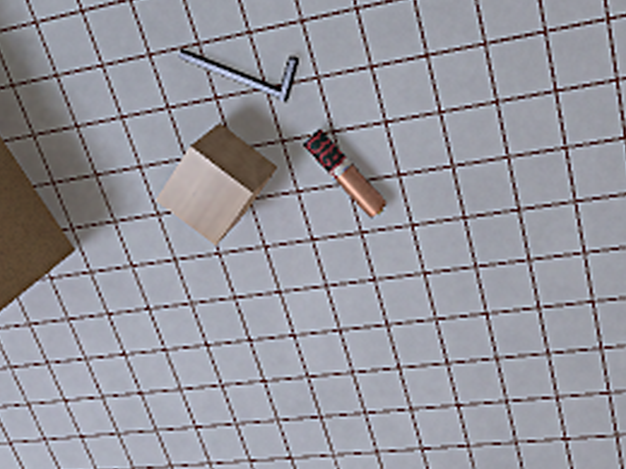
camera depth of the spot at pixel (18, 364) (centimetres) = 52
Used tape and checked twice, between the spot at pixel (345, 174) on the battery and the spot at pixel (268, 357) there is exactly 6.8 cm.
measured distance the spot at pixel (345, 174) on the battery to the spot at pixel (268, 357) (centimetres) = 6.8
